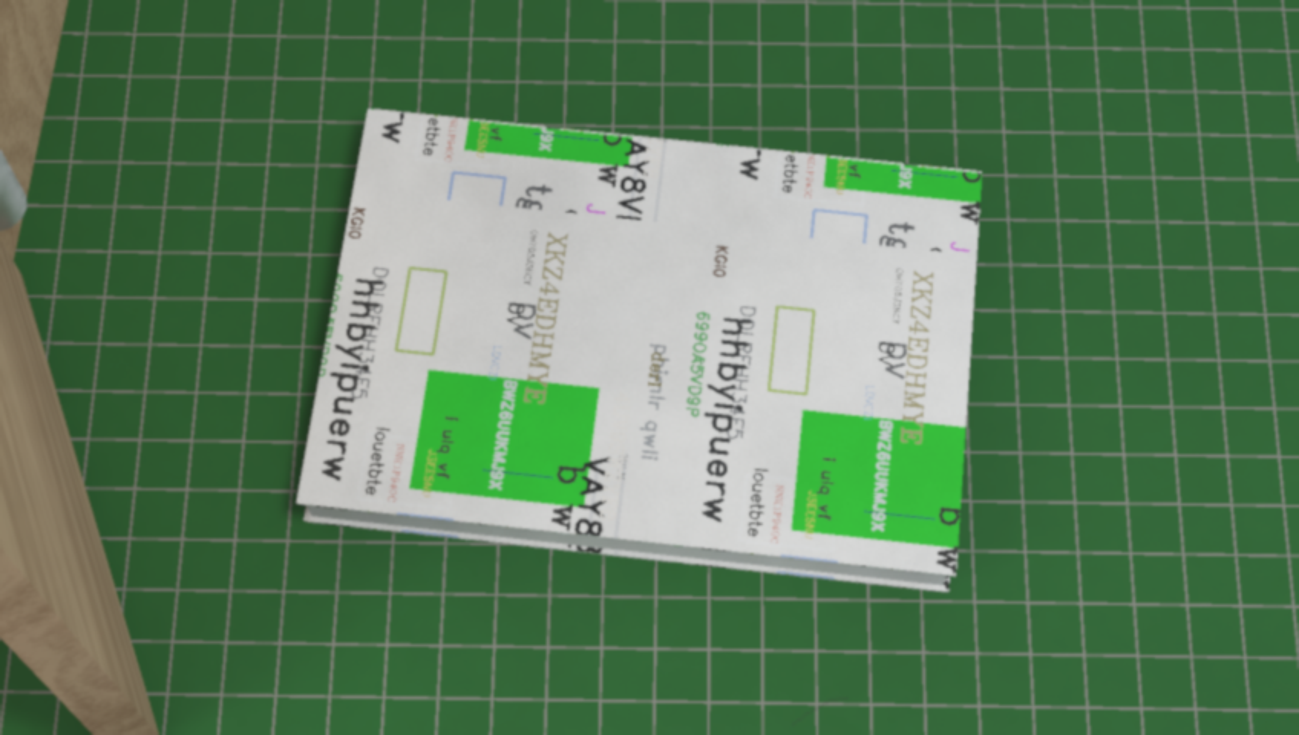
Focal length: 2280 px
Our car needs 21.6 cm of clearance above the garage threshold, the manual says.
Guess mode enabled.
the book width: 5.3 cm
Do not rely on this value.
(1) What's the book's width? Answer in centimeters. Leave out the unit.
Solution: 13.1
